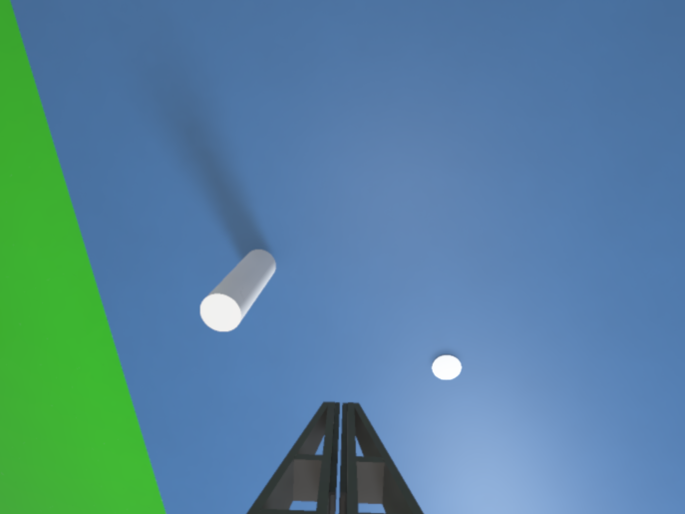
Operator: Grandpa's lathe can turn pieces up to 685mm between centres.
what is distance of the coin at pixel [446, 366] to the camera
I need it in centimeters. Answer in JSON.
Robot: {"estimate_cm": 33.8}
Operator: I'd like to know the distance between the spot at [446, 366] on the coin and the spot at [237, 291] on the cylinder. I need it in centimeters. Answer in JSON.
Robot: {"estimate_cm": 18.9}
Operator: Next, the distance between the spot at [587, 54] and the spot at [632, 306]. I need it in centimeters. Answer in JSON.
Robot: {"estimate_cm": 18.7}
